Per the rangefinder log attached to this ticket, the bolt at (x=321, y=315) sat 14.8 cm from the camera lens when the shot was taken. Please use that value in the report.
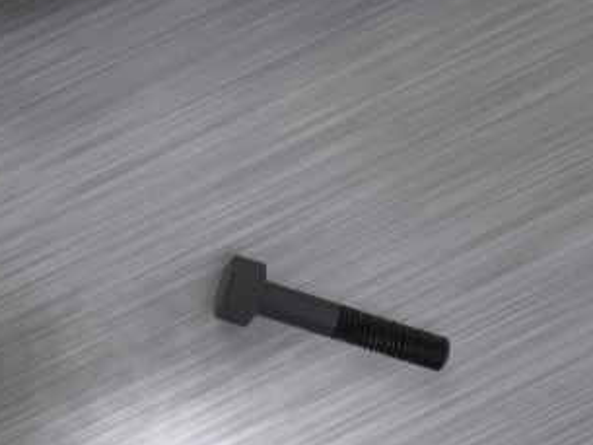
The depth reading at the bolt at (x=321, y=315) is 14.8 cm.
